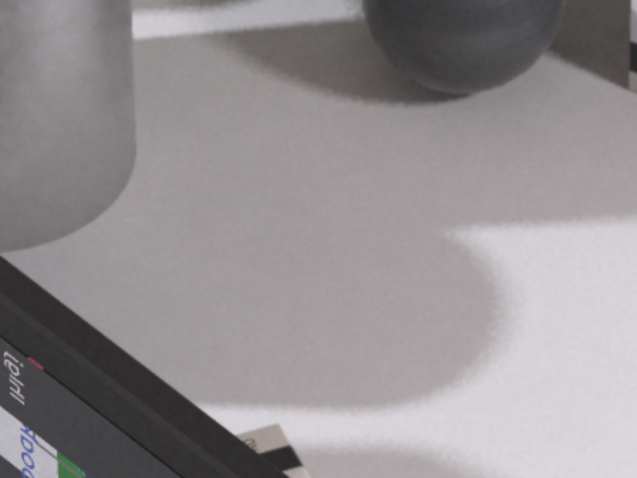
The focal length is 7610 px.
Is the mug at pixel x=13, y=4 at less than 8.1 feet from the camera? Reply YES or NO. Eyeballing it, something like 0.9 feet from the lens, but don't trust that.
YES
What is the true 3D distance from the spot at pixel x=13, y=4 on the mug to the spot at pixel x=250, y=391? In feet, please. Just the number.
0.4
